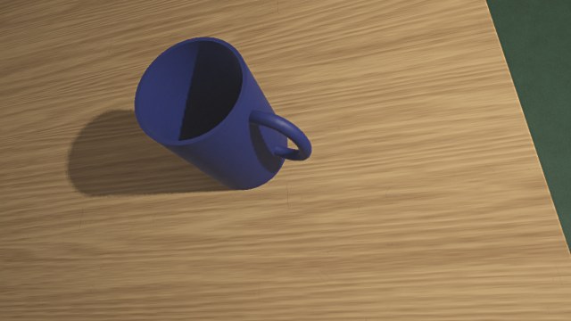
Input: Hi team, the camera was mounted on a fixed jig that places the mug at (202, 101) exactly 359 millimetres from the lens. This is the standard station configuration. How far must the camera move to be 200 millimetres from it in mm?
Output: 159 millimetres
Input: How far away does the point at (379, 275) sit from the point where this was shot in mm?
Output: approx. 313 millimetres
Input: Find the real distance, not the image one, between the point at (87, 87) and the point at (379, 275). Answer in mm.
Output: approx. 464 millimetres
